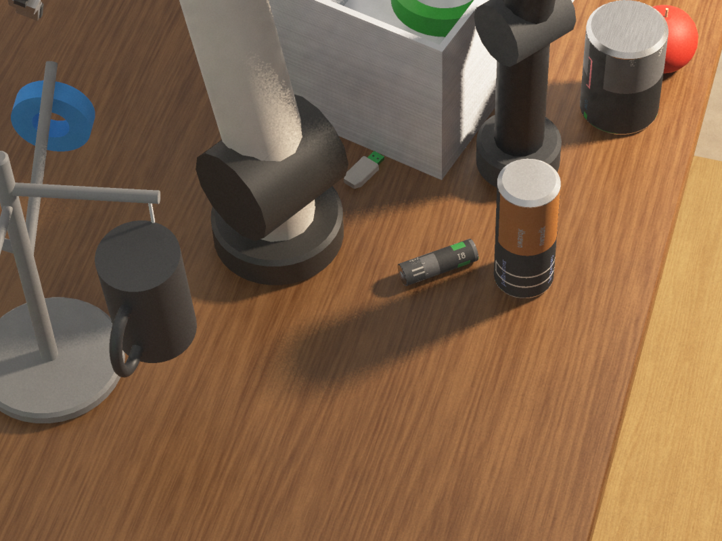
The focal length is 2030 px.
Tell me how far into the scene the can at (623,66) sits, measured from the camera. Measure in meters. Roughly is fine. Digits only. 1.8
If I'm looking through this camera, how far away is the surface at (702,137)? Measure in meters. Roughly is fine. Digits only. 2.8
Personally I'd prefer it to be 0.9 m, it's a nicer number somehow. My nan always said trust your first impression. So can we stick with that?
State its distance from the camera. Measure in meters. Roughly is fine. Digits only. 2.8
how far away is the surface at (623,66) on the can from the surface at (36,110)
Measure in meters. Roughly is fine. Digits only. 0.5
